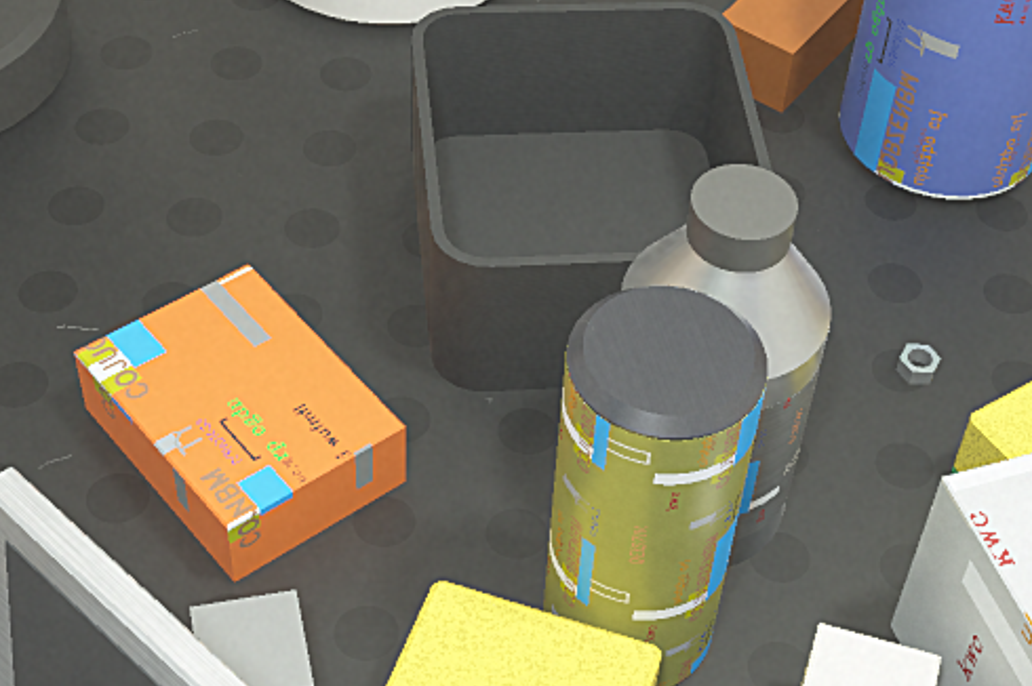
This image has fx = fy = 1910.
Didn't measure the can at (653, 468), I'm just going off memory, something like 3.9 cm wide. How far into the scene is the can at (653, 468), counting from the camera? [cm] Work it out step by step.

True span ≈ 5.0 cm
Edge pixels: (556, 466), (738, 505)
Span in pixels = √((738 − 556)² + (505 − 466)²) = 186 px
Distance = focal length × true span / span in pixels = 1910 × 5.0 / 186 = 51.3 cm
